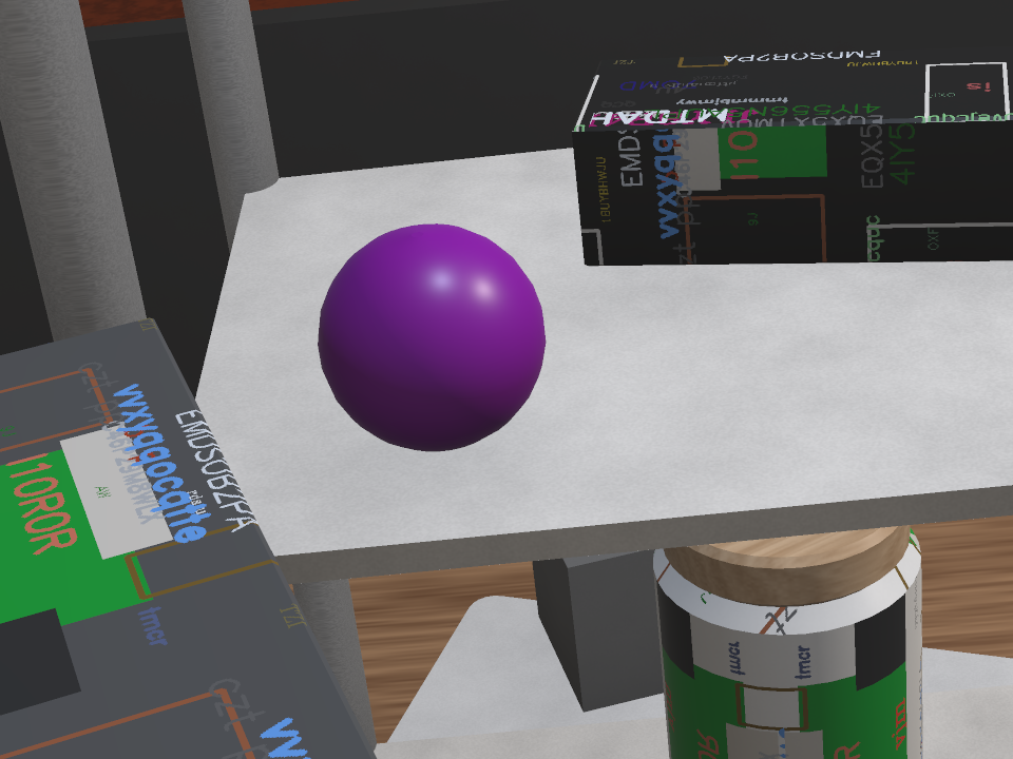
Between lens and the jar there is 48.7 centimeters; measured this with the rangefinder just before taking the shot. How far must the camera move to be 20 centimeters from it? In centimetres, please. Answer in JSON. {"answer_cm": 28.7}
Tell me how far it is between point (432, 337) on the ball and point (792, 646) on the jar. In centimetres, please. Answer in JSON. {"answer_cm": 15.3}
